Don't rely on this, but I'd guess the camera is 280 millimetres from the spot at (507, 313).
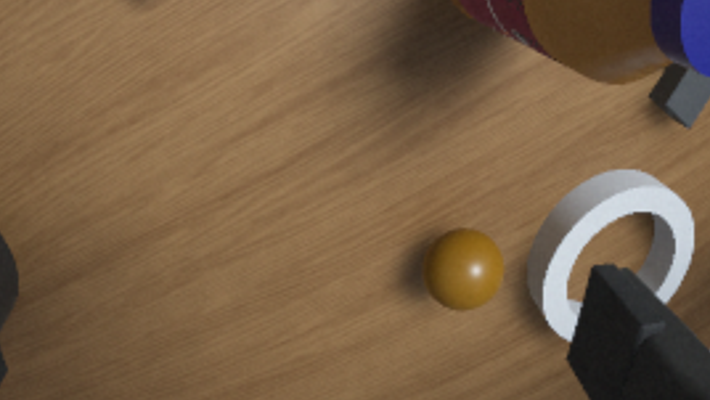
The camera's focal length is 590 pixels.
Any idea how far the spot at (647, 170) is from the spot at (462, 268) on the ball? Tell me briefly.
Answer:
Roughly 136 millimetres.
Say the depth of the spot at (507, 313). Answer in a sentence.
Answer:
It's roughly 352 millimetres from the lens.
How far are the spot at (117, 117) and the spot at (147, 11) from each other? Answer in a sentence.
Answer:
It comes to 54 millimetres.
